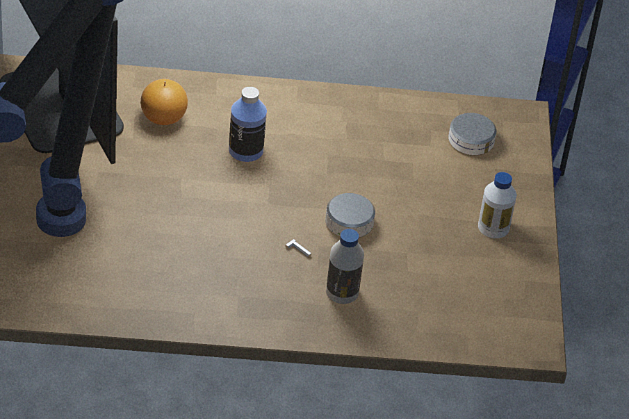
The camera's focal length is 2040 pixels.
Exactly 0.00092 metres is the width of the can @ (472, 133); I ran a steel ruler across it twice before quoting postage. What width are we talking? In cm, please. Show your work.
0.00092 metres can't be right, so I'll go by the picture.
Depth ≈ 369.9 cm
Edges: (450, 130), (495, 137)
Apparent span = sqrt((495 - 450)^2 + (137 - 130)^2) = 46 px
True span = depth * apparent span / focal length = 369.9 * 46 / 2040 = 8.3 cm
